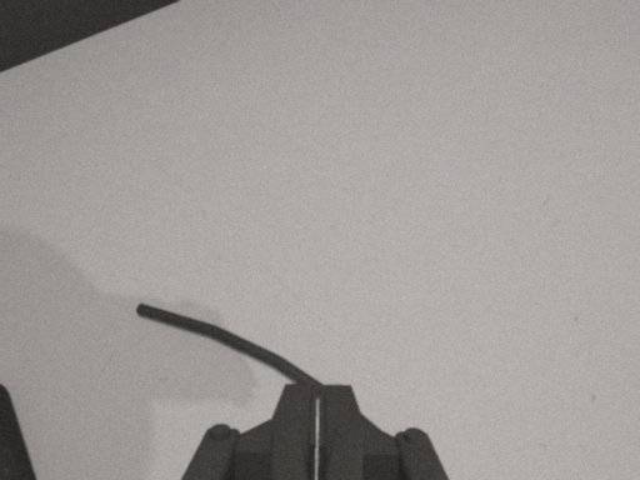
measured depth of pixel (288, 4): 41.9 cm
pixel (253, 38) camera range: 37.9 cm
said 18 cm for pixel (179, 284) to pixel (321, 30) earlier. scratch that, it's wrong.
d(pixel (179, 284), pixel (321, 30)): 25.5 cm
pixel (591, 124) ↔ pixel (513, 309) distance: 14.2 cm
